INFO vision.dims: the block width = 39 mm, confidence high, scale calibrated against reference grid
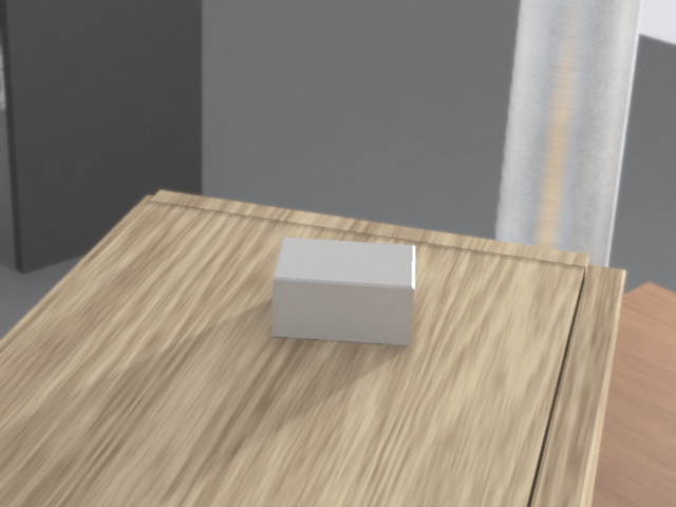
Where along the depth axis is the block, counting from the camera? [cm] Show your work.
True size = 3.9 cm (your figure)
Edges: (272, 286), (413, 296)
Size in pixels = √((413 - 272)² + (296 - 286)²) = 141 px
Focal length ≈ 1380 px
Distance from the camera = focal length × true size / size in pixels = 1380 × 3.9 / 141 = 38.2 cm
